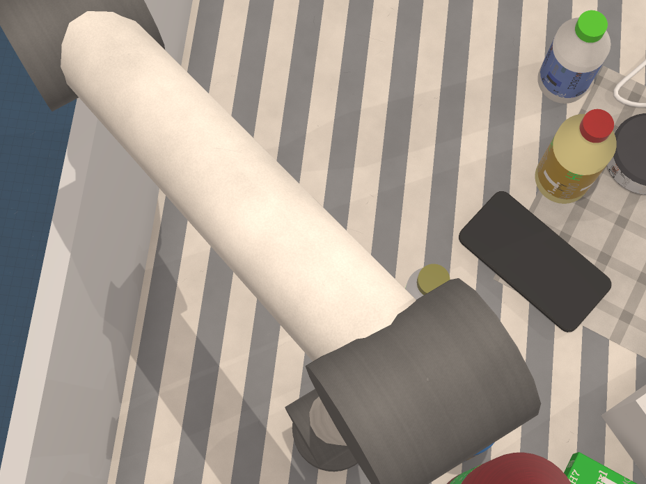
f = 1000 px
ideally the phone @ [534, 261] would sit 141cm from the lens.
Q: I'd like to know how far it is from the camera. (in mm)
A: 1064 mm
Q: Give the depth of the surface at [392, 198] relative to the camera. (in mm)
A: 1093 mm
